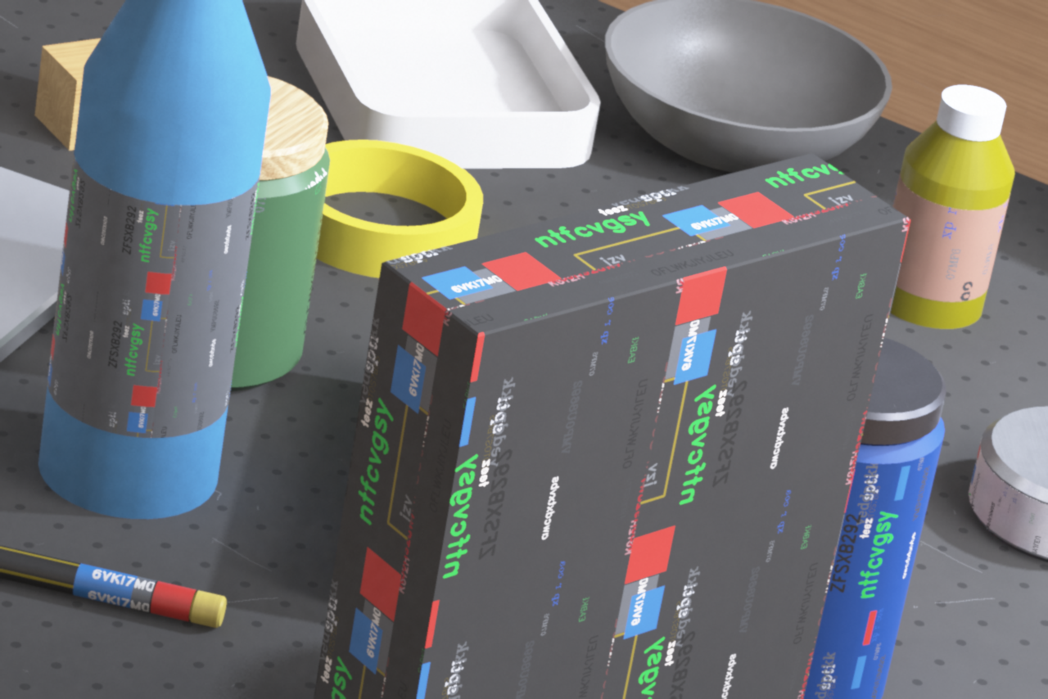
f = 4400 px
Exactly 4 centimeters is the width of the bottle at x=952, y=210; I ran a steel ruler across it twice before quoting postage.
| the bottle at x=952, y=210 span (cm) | 9 |
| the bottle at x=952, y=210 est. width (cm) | 4 |
